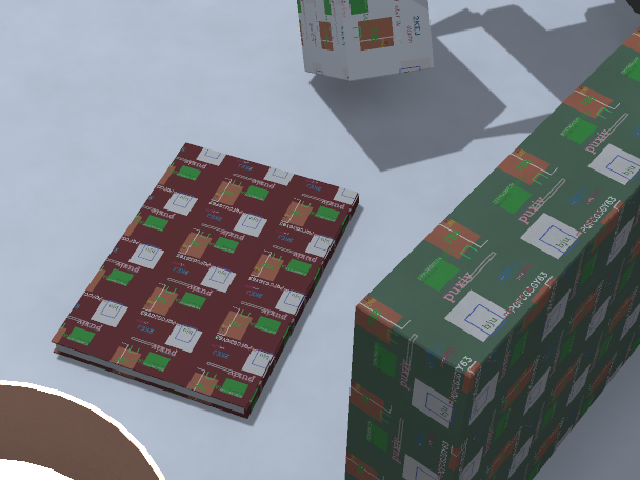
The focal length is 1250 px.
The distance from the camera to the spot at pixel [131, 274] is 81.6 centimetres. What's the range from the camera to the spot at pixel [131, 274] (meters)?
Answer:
0.816m
